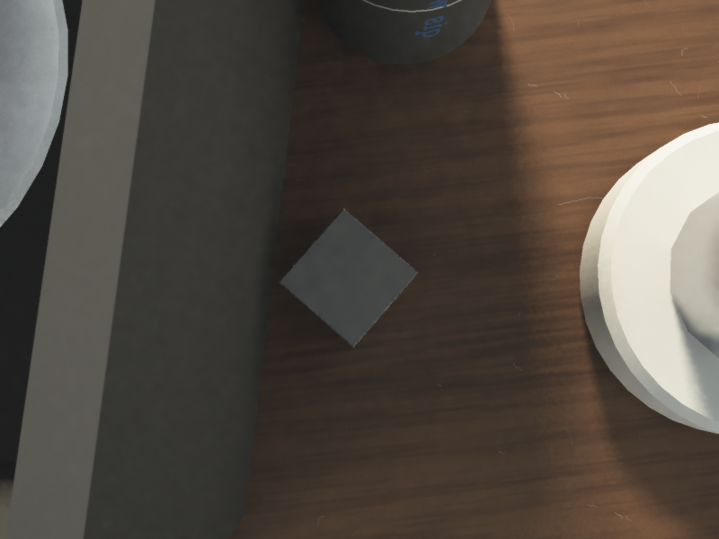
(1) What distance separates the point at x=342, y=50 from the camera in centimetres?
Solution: I'd say 36.6 centimeters.
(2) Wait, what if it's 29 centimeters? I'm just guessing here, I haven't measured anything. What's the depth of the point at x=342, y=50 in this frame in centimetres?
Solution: Somewhere near 36.6 centimeters.
